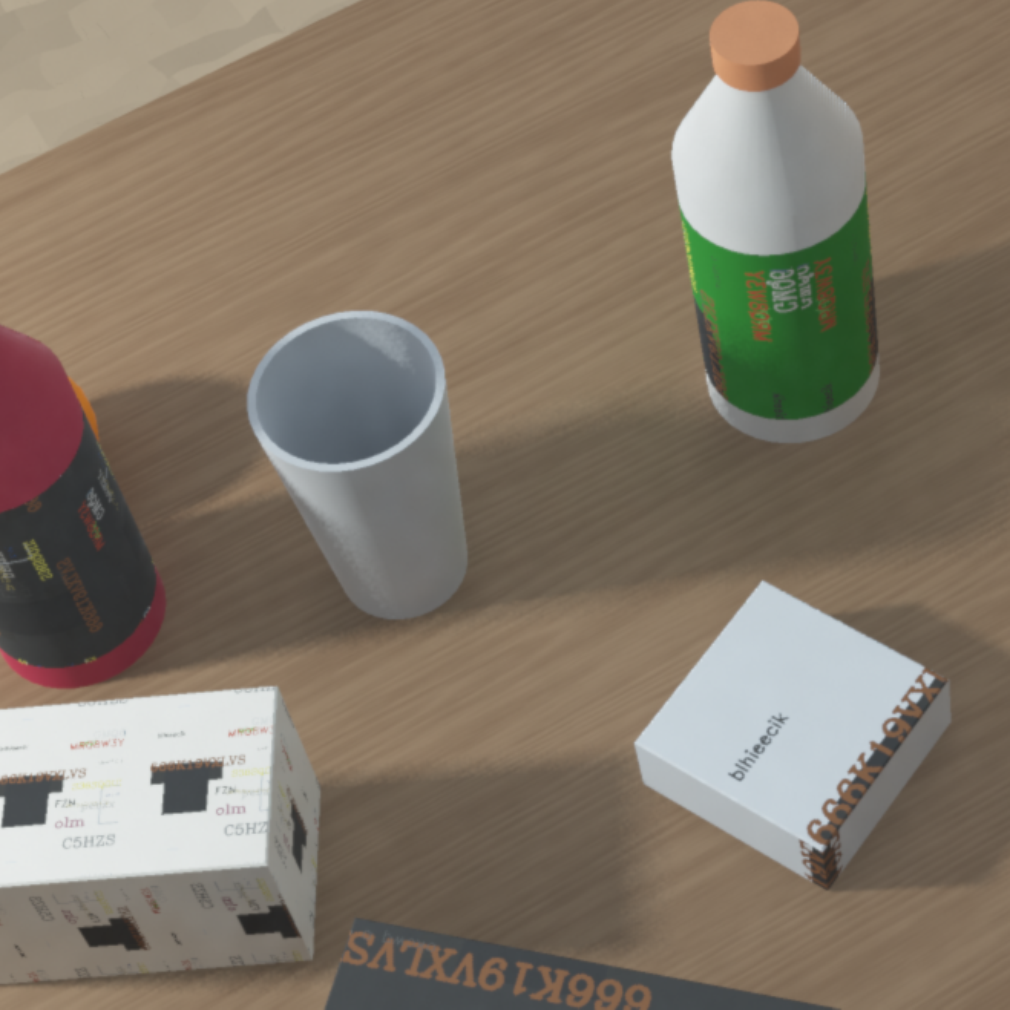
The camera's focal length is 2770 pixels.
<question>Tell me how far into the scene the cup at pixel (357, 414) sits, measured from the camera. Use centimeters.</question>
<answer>101.6 centimetres</answer>
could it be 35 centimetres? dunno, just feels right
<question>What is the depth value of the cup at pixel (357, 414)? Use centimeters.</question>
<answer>101.6 centimetres</answer>
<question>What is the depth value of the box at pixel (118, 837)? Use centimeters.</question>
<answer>91.1 centimetres</answer>
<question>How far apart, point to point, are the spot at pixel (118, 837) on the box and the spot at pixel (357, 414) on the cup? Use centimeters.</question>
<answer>18.8 centimetres</answer>
